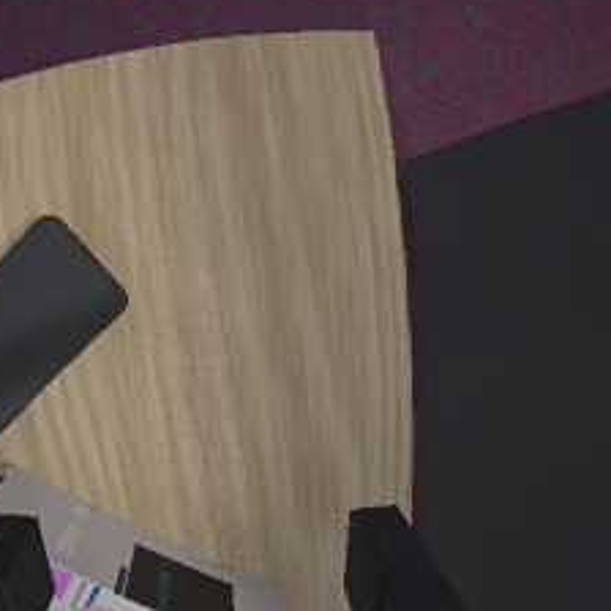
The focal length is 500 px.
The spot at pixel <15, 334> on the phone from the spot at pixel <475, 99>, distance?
A string stretched from the spot at pixel <15, 334> on the phone to the spot at pixel <475, 99> would measure 1035 mm.
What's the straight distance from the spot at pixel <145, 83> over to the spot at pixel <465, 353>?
From the spot at pixel <145, 83> to the spot at pixel <465, 353> it is 722 mm.
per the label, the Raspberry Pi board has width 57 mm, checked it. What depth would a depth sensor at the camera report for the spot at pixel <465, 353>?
The distance from the camera to the spot at pixel <465, 353> is 845 mm.
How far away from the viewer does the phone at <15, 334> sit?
The depth at the phone at <15, 334> is 251 mm.
